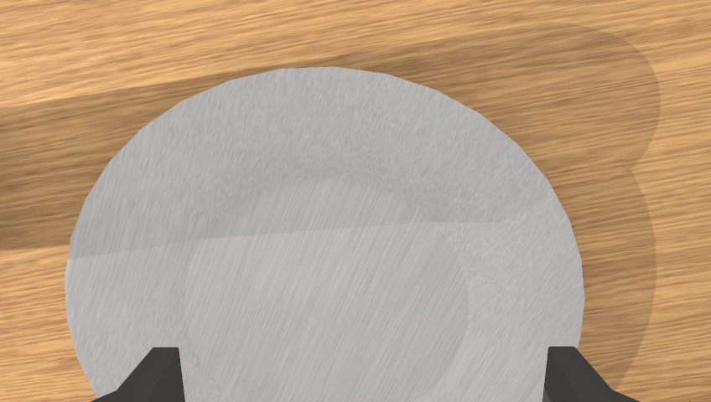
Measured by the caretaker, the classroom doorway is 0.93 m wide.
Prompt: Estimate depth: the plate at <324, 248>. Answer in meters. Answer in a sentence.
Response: I'd estimate 0.268 m.

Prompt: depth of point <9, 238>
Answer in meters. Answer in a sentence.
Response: That's 0.27 m.

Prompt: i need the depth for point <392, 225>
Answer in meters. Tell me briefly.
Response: About 0.263 m.

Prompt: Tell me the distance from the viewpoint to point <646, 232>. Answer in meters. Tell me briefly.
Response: About 0.269 m from the camera.

